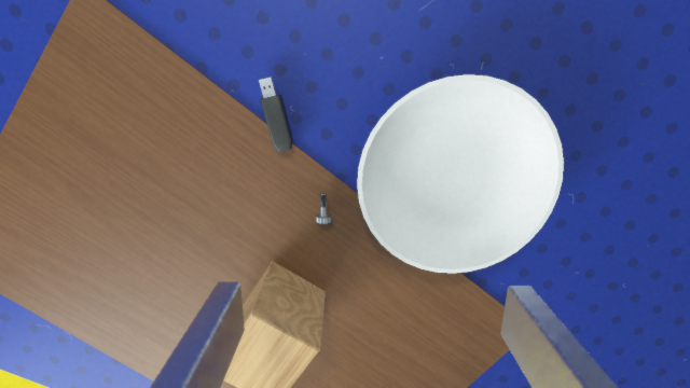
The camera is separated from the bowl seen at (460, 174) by 26.4 cm.
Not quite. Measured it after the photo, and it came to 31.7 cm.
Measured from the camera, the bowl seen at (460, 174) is 31.7 cm away.
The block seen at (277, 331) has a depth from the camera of 27.3 cm.
